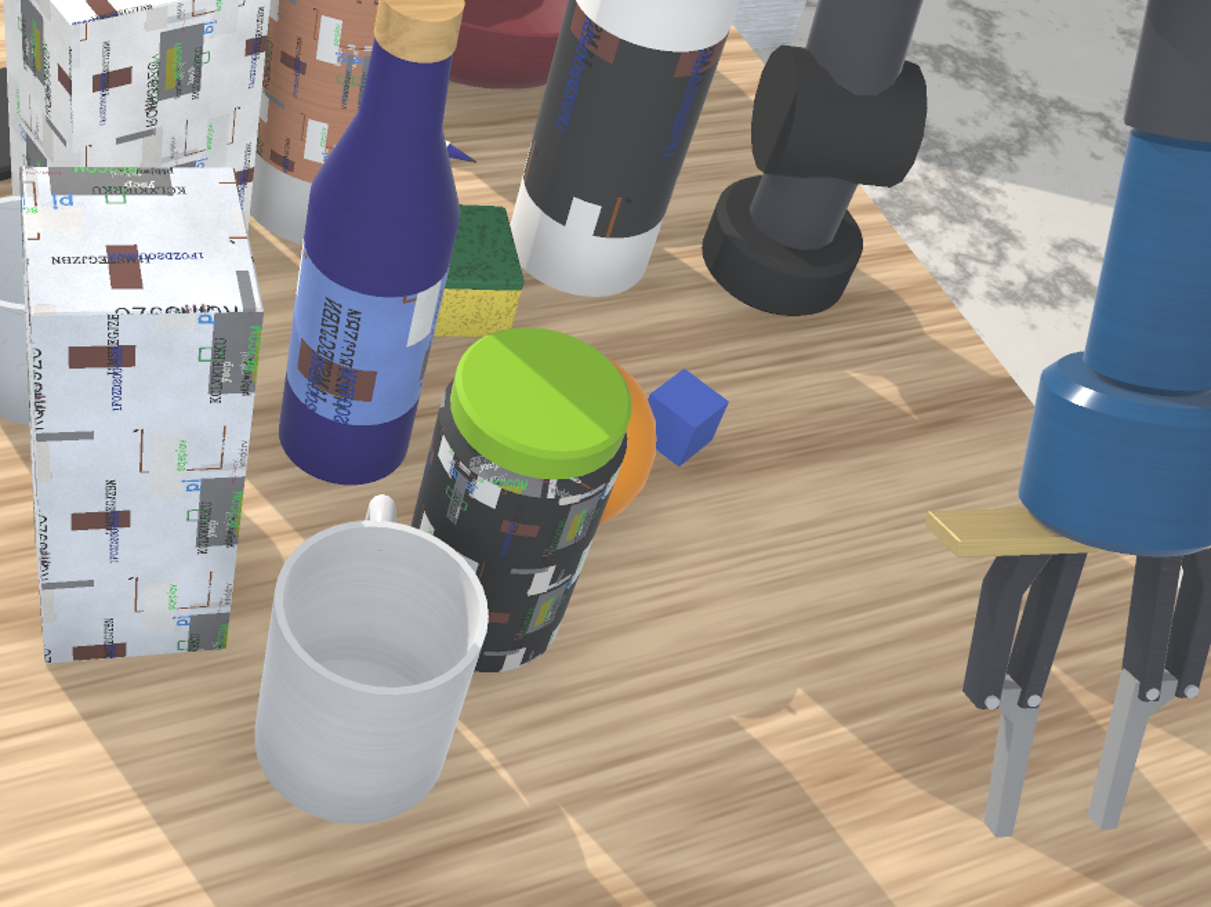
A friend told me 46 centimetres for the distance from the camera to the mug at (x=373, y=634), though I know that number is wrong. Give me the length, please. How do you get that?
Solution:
Distance from the camera ≈ 60.1 cm
Edge pixels: (313, 815), (407, 526)
Span in pixels = √((407 - 313)² + (815 - 526)²) = 304 px
Focal length ≈ 1610 px
Physical span = distance from the camera · span in pixels / focal length = 60.1 · 304 / 1610 = 11.3 cm
